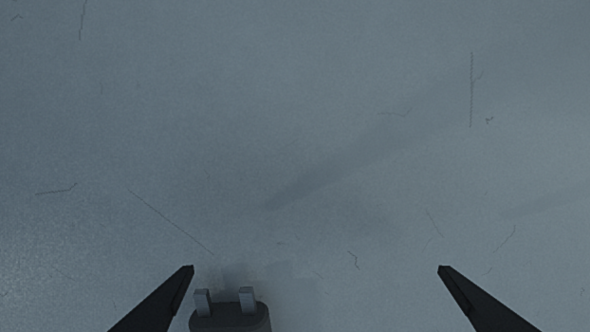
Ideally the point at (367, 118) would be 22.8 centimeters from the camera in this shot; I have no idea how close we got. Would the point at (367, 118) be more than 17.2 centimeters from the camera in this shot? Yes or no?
No.
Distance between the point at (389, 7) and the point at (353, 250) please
About 10.3 centimeters.
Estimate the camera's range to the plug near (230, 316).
About 14.1 centimeters.
